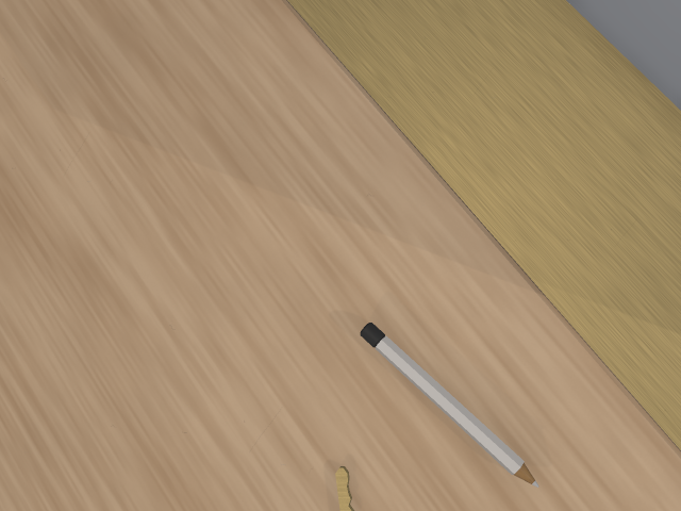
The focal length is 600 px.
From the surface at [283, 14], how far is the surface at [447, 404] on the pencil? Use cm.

Approx. 22.9 centimetres.

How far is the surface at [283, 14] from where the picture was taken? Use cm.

Approx. 33.6 centimetres.

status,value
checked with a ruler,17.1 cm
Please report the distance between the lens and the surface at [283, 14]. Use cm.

17.1 centimetres.

